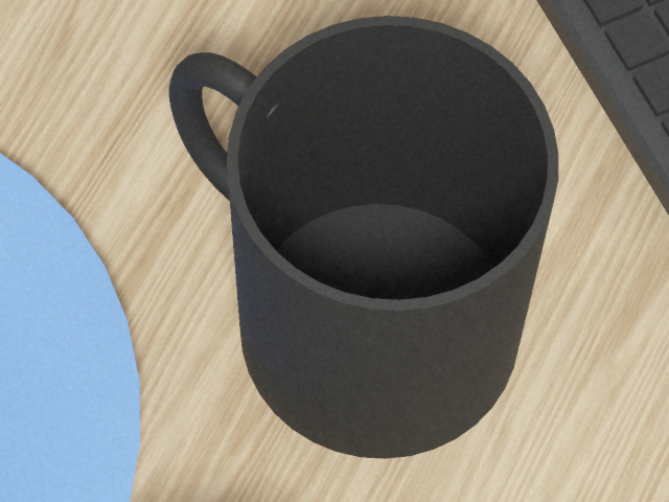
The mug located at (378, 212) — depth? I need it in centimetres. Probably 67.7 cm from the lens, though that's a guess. 66.3 cm
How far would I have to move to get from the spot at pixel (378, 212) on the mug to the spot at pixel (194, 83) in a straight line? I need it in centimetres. 10.1 cm
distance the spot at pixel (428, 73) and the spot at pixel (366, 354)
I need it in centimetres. 8.6 cm
